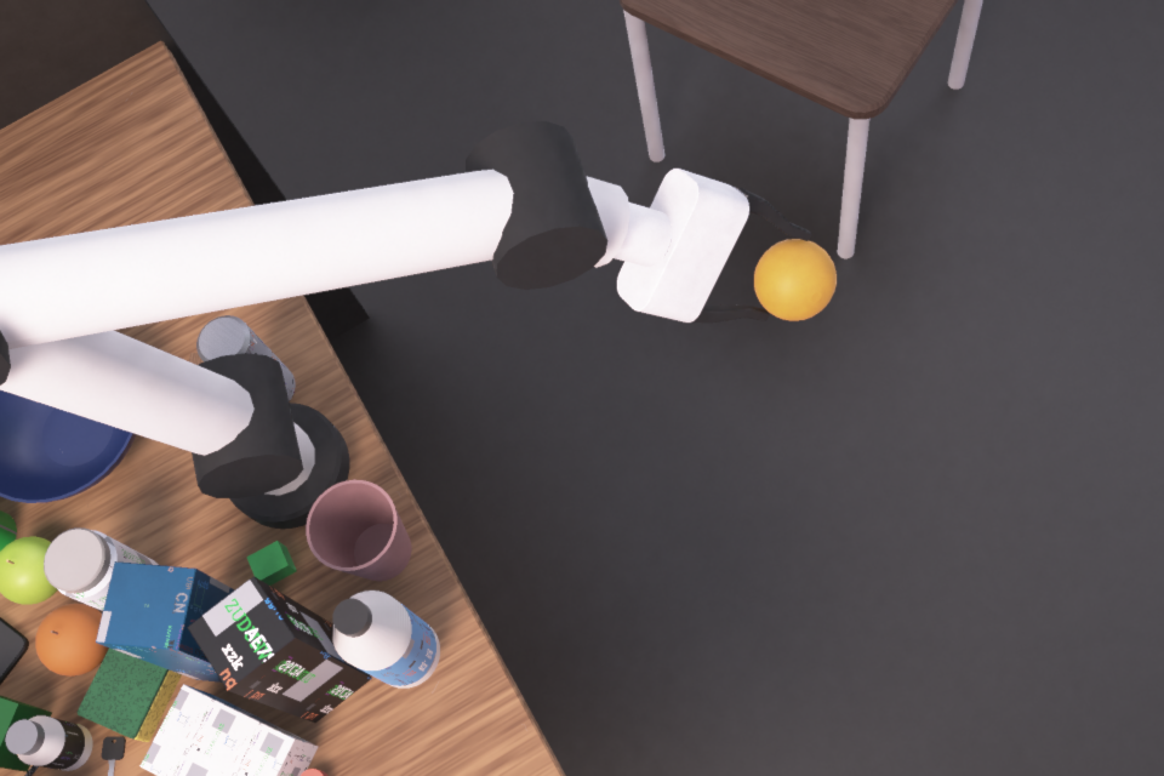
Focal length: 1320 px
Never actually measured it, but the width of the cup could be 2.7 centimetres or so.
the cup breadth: 9.7 centimetres
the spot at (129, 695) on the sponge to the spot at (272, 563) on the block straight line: 17.6 centimetres
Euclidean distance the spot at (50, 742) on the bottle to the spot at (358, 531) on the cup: 33.2 centimetres
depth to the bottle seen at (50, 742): 119.3 centimetres
